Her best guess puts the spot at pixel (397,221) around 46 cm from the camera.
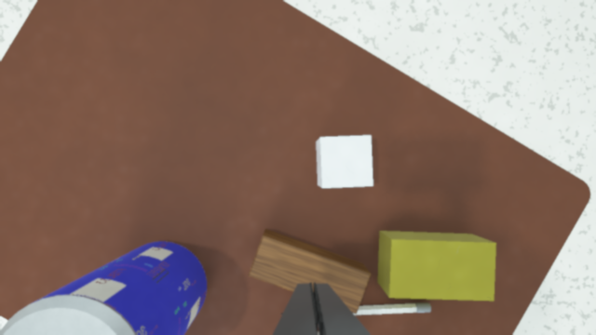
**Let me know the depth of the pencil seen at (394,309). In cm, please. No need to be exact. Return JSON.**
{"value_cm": 24}

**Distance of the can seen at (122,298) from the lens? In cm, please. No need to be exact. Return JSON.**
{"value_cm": 15}

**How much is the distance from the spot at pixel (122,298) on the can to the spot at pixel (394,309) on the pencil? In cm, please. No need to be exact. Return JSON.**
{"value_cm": 20}

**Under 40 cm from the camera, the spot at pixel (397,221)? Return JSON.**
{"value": true}

